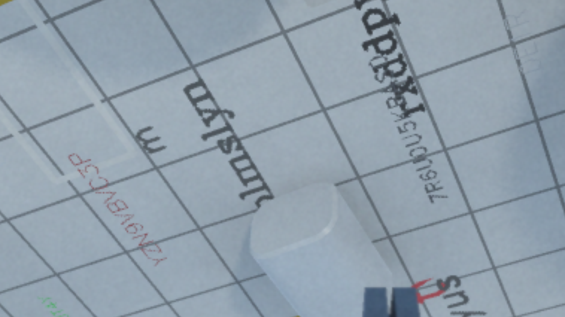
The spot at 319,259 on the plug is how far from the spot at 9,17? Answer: 112 mm.
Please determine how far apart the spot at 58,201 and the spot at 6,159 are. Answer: 22 mm.
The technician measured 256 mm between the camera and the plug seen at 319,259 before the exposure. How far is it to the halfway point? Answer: 128 mm.
